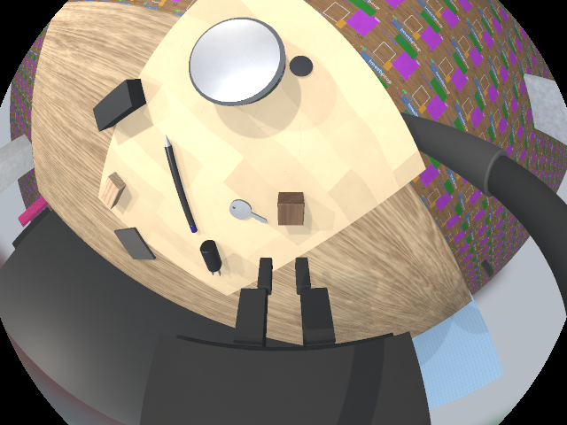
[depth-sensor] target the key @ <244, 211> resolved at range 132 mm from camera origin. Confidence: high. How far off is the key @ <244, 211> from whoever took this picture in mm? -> 132 mm
